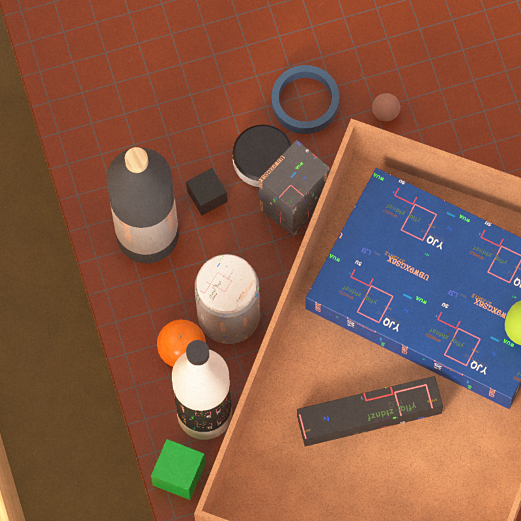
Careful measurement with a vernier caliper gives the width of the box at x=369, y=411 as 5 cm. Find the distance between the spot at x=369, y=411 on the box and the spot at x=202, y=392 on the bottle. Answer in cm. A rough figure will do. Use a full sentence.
The straight-line distance between the spot at x=369, y=411 on the box and the spot at x=202, y=392 on the bottle is 27 cm.
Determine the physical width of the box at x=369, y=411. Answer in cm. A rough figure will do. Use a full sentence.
The physical width of the box at x=369, y=411 comes out to 5 cm.
